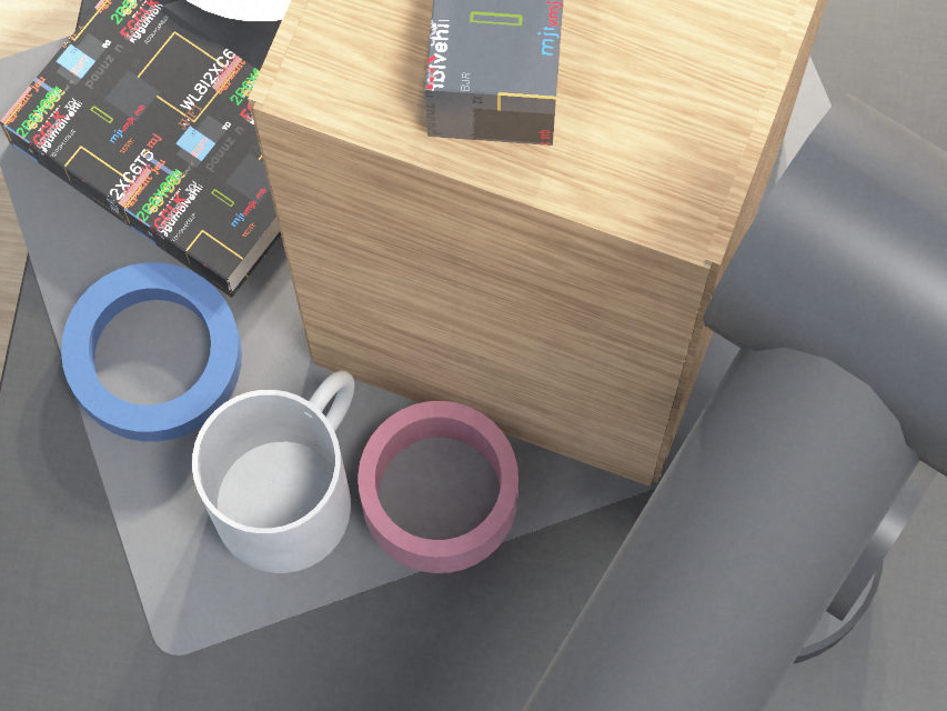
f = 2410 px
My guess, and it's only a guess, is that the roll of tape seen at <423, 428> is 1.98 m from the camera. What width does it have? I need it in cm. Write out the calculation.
Distance from the camera ~ 144.5 cm
Edges: (359, 487), (517, 487)
Size in the image = 517 - 359 = 158 px
Actual size = distance from the camera * size in the image / focal length = 144.5 * 158 / 2410 = 9.5 cm
